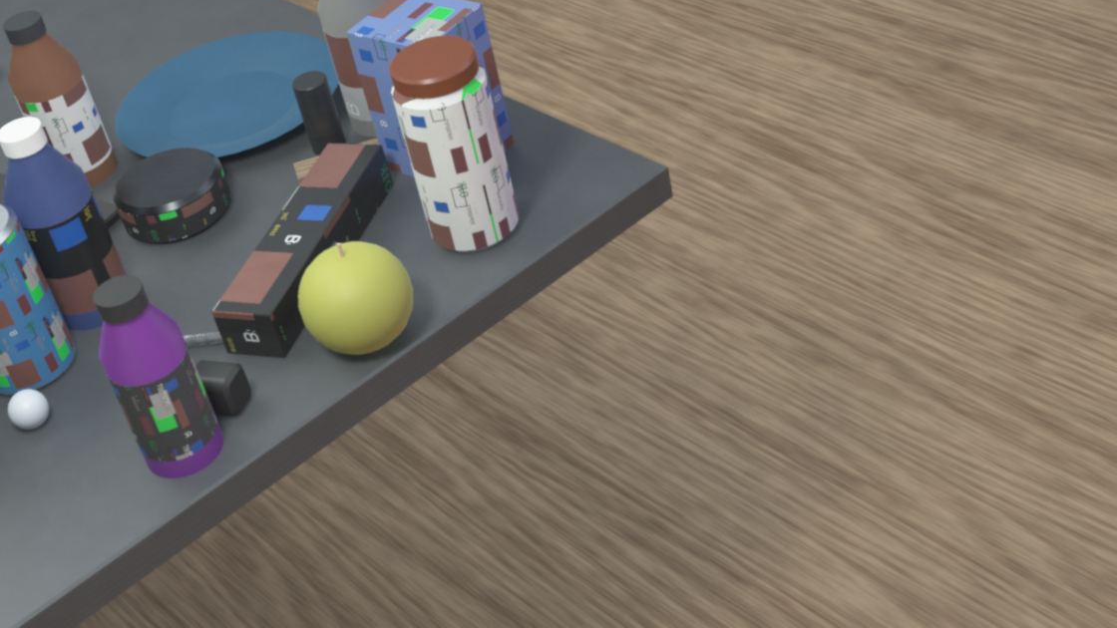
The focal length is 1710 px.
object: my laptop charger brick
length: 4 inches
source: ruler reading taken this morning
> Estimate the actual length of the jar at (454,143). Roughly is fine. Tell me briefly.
Probably 6 inches.
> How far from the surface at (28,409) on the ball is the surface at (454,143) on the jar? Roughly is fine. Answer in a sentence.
My estimate is 13 inches.
